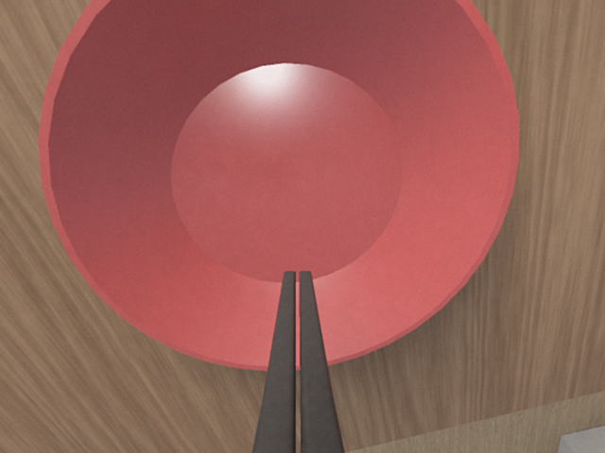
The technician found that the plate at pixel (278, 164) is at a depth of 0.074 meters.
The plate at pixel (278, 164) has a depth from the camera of 0.074 meters.
